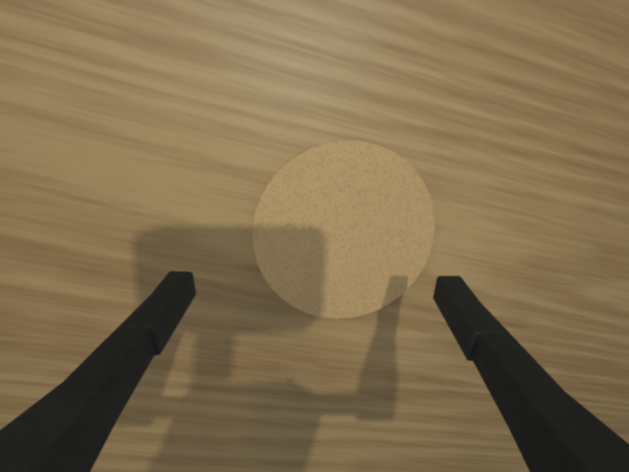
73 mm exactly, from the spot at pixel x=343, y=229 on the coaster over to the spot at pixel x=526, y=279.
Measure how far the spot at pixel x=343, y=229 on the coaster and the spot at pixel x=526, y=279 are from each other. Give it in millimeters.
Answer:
73 mm.
